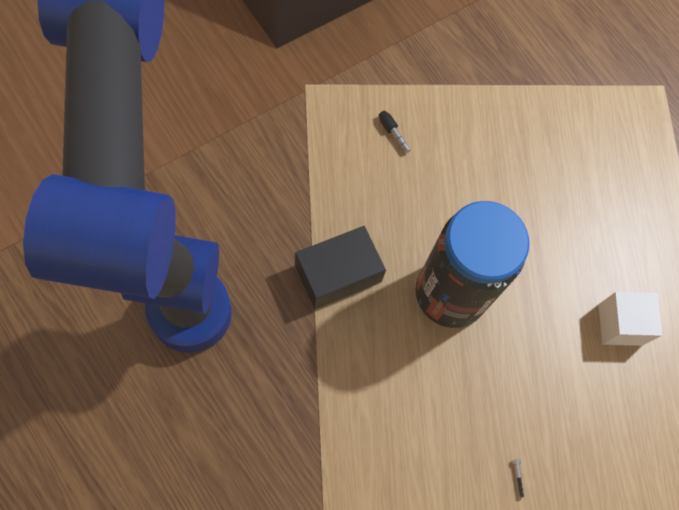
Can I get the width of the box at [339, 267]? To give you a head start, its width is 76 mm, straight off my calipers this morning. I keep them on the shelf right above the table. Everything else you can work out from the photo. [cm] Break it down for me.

Real span = 7.6 cm (your figure)
There's nothing to calculate: the width is 7.6 cm.
